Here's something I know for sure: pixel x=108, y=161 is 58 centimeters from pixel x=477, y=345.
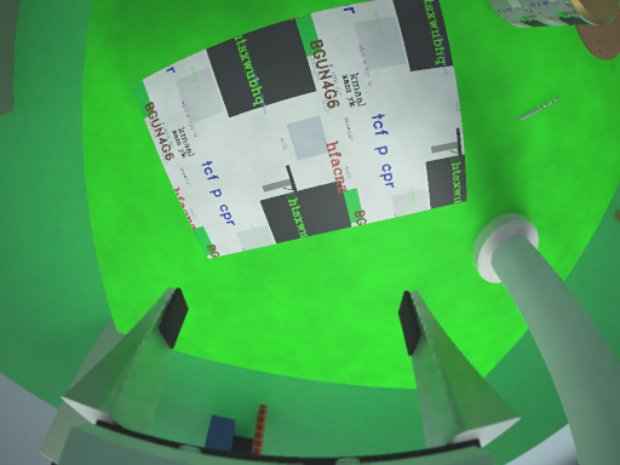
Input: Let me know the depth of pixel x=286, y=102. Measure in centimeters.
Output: approximately 24.7 cm
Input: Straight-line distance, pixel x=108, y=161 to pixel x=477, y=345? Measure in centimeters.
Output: 58 cm
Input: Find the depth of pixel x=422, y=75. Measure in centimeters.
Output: approximately 22.8 cm
